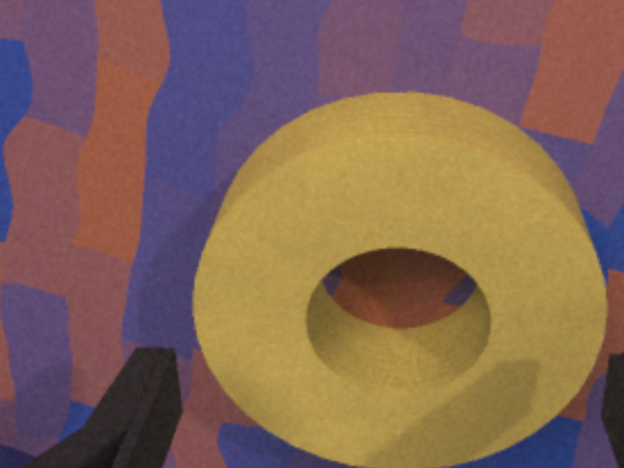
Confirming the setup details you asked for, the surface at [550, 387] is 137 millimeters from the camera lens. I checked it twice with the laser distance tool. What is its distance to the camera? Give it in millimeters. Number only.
137
